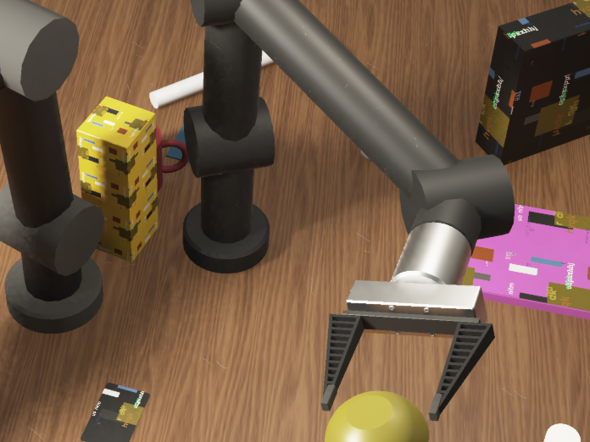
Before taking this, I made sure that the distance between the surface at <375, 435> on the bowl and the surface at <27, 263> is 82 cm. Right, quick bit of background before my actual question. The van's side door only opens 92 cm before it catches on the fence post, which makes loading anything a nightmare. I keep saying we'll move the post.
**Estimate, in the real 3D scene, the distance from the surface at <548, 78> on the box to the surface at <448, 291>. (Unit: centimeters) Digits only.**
86

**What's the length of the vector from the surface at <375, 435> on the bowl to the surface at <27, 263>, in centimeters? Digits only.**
82

